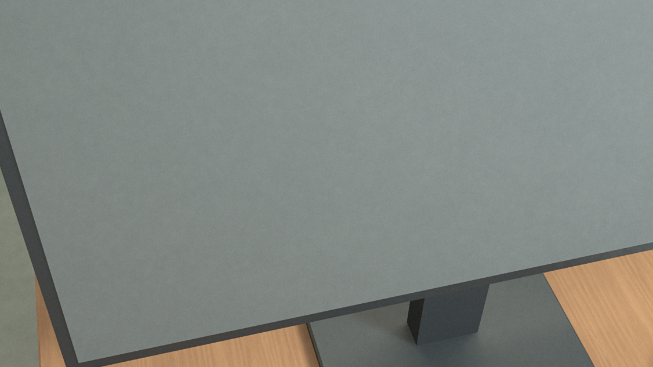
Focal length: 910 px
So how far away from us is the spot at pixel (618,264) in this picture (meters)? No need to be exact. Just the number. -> 0.84
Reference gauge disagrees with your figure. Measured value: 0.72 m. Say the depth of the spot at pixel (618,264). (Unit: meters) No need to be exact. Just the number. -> 0.72
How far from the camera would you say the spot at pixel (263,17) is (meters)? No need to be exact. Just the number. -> 0.4
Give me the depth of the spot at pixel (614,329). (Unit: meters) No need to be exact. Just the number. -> 0.68
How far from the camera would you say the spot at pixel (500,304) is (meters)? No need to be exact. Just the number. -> 0.68
